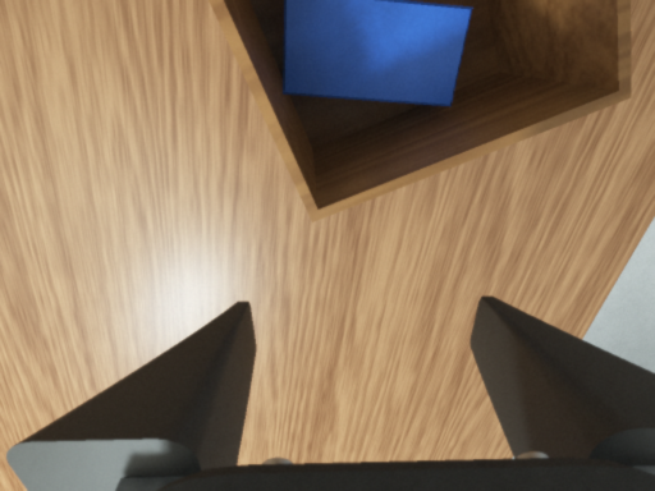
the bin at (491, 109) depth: 5.7 in.
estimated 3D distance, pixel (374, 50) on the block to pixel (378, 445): 12 in.
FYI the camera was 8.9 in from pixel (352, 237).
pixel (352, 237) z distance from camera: 8.9 in.
